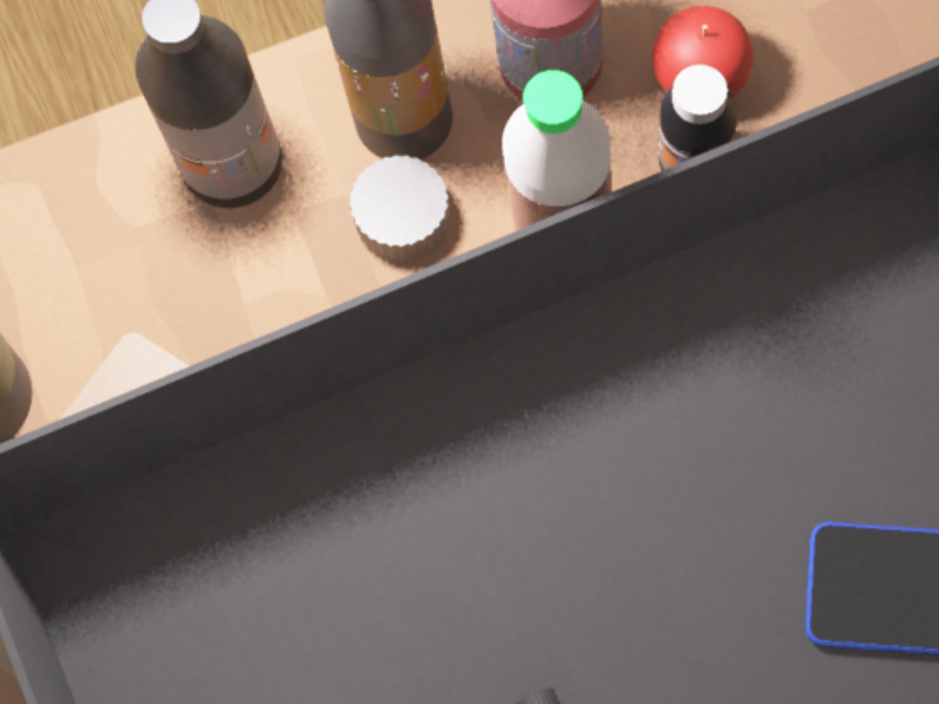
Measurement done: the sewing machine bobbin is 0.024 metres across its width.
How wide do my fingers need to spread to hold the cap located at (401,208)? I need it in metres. Maybe 0.06 metres.
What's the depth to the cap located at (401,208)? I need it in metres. Somewhere near 1.33 metres.
